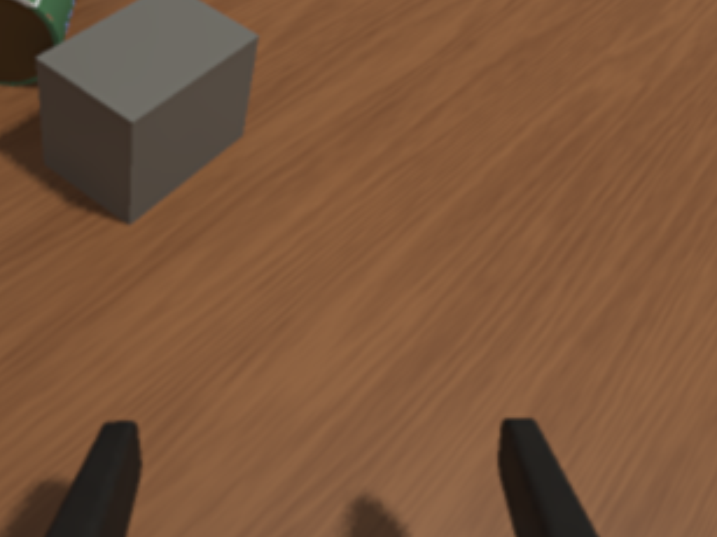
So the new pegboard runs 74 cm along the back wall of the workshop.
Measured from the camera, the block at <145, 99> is 18.7 cm away.
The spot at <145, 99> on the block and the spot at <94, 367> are 6 cm apart.
